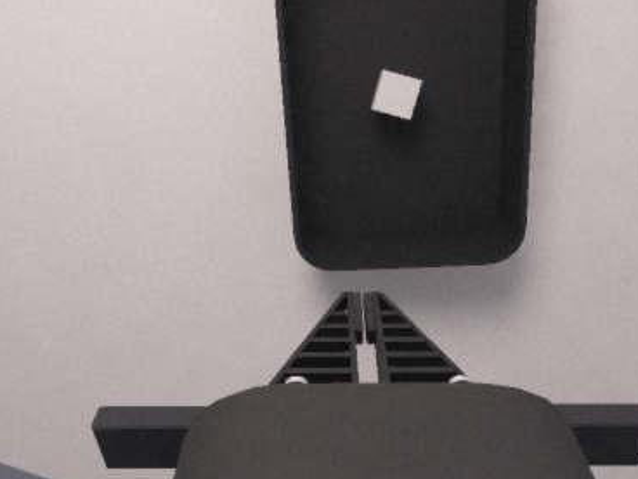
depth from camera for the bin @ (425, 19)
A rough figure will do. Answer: The bin @ (425, 19) sits about 33 centimetres away.
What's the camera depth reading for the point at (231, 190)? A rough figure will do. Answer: 38 centimetres or so.
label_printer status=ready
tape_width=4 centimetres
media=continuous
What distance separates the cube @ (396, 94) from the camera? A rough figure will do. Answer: About 32 centimetres from the camera.
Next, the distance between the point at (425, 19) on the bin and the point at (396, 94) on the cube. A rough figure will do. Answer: It comes to 6 centimetres.
